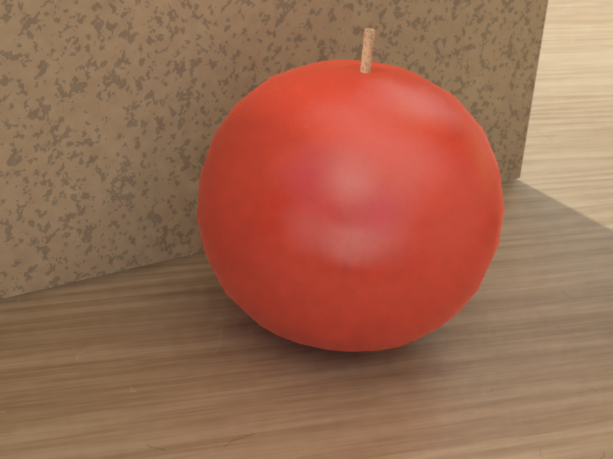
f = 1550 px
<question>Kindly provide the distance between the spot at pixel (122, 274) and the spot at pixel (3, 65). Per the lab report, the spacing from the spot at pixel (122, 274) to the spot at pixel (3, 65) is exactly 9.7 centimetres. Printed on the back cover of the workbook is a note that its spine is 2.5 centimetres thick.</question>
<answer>Based on your figure, 9.7 centimetres.</answer>
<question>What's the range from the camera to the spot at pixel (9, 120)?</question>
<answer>That's 49.7 centimetres.</answer>
